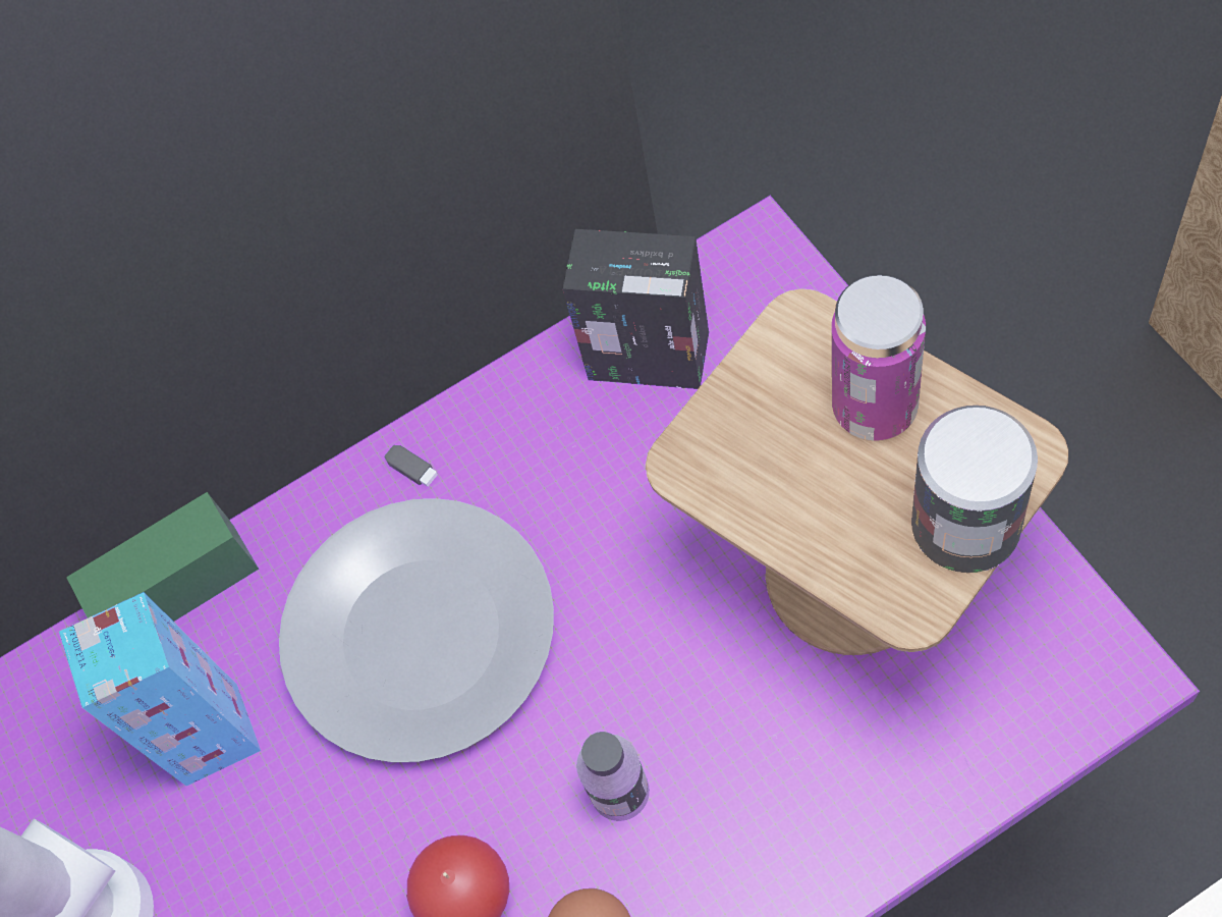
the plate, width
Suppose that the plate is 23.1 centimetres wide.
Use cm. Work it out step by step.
Physical size = 23.1 cm, as given
No estimate is needed, so the answer is 23.1 cm.
